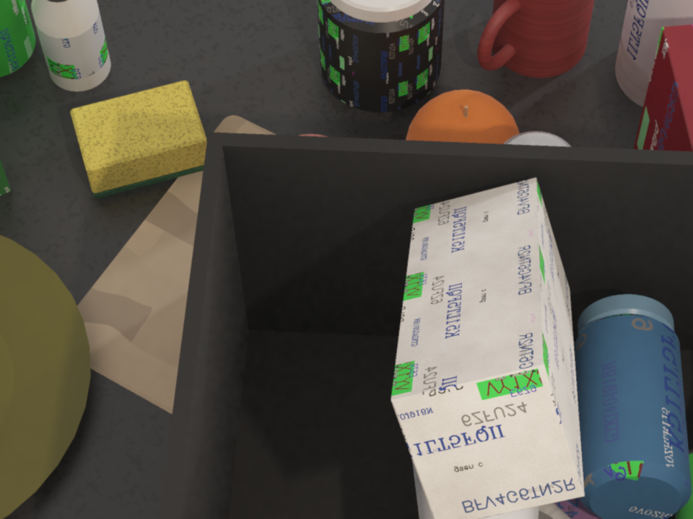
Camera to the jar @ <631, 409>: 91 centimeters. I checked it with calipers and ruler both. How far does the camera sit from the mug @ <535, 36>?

~116.1 centimeters.

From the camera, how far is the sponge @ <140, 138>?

~113.3 centimeters.

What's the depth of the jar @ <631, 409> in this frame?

91 centimeters.

